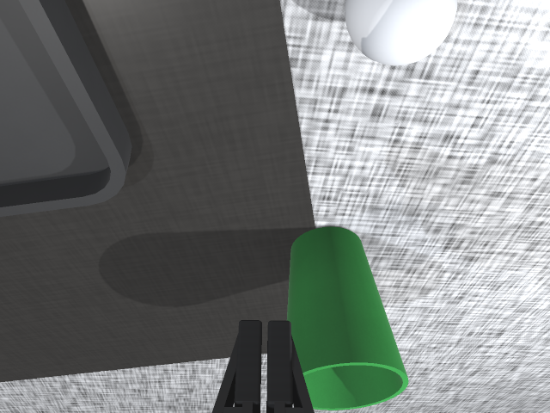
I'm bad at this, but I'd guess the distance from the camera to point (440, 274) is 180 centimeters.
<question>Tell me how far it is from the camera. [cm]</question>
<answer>35 cm</answer>
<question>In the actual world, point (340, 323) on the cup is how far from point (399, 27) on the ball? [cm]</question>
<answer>14.9 cm</answer>
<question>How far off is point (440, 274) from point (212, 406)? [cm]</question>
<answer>31.8 cm</answer>
